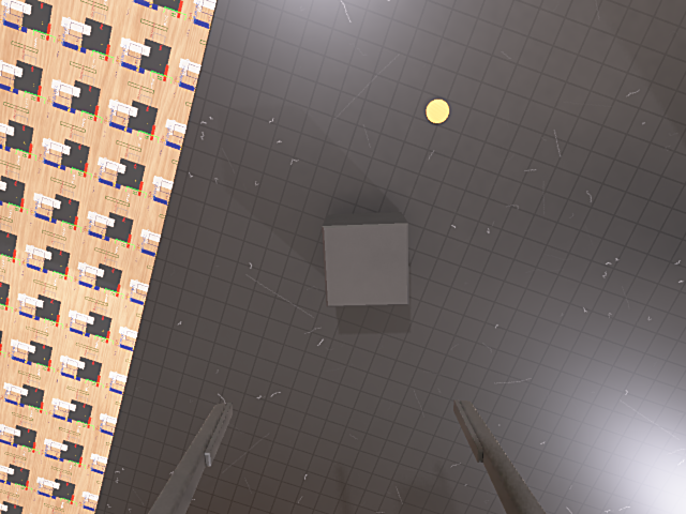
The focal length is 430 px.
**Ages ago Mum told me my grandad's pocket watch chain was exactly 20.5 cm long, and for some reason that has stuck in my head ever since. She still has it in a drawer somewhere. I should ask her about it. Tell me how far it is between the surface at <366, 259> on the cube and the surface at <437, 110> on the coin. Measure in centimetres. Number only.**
13.5

